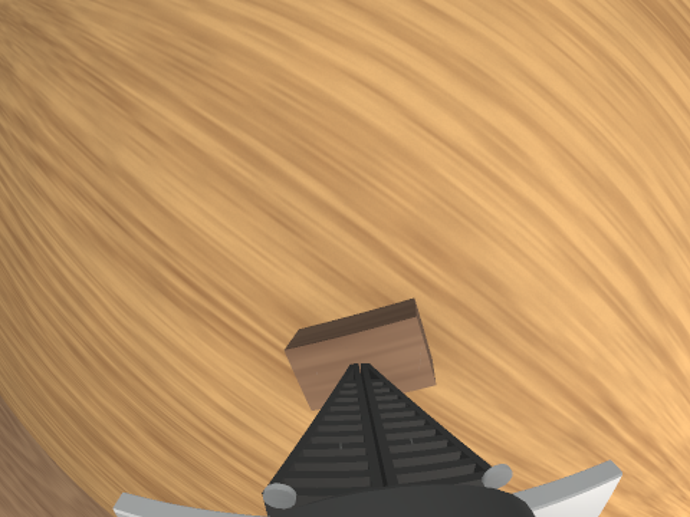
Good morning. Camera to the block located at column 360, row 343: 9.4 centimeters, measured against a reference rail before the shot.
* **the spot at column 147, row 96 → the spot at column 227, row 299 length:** 8.4 centimeters
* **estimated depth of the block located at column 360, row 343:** 9.4 centimeters
